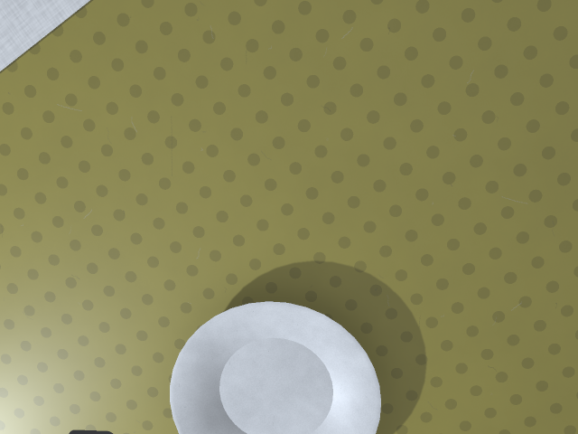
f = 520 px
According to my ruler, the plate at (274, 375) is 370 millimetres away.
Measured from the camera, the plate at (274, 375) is 370 millimetres away.
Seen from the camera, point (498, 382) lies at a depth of 363 millimetres.
